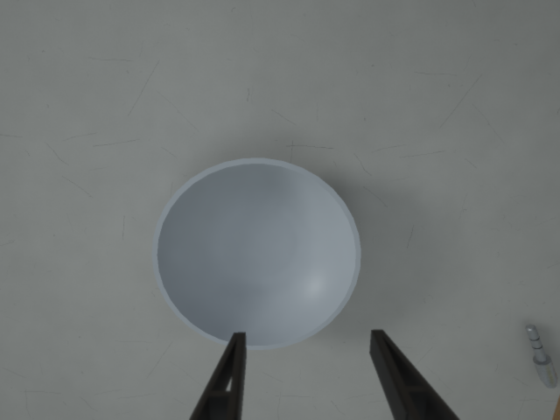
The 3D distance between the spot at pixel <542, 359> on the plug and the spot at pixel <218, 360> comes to 22.7cm.
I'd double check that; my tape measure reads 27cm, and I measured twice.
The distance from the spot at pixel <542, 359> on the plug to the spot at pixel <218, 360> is 27cm.
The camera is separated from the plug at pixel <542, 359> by 32.6cm.
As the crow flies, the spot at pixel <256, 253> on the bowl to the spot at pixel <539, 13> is 25.2cm.
